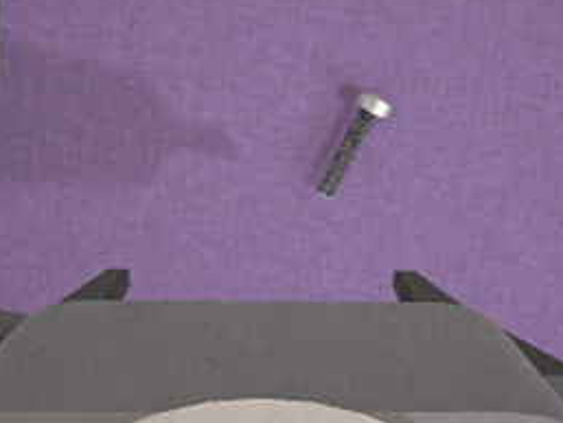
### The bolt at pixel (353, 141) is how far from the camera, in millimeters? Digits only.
243

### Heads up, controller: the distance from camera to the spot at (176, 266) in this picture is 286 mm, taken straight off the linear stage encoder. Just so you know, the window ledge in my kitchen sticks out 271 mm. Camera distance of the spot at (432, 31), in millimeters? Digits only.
236

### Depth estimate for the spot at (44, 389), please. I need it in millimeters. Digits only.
70

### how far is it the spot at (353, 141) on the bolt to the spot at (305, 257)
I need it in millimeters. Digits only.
75

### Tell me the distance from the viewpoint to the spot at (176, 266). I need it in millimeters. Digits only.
286

